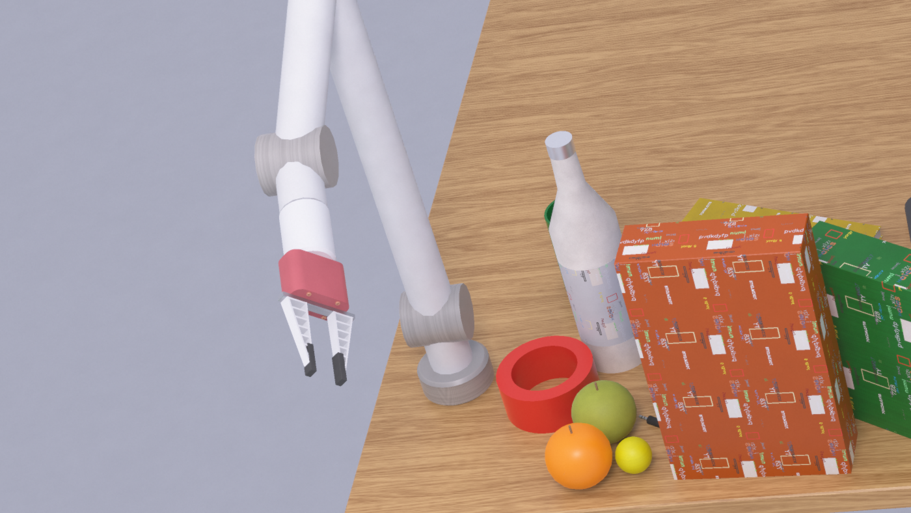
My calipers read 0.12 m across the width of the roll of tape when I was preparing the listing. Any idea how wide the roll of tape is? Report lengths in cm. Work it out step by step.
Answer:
Real size = 12.0 cm, as given
There's nothing to calculate: the width is 12.0 cm.
